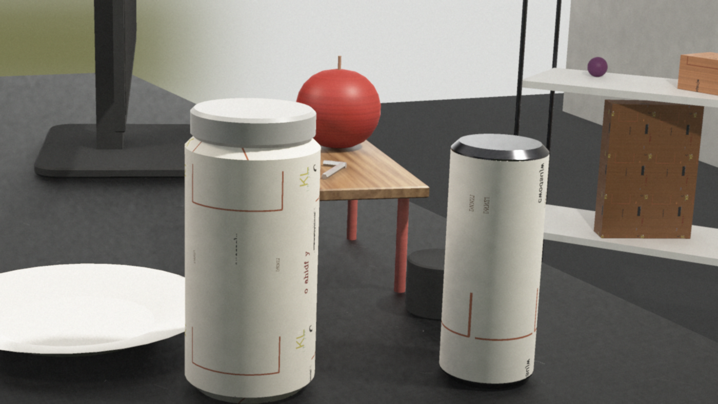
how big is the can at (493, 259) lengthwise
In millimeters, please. 139 mm
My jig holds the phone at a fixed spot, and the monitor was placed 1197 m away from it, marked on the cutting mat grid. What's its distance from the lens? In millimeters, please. I think there's been a mix-up: it looks like 1197 mm, not 1197 m.
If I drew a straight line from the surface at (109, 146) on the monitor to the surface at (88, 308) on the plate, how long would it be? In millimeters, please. 456 mm
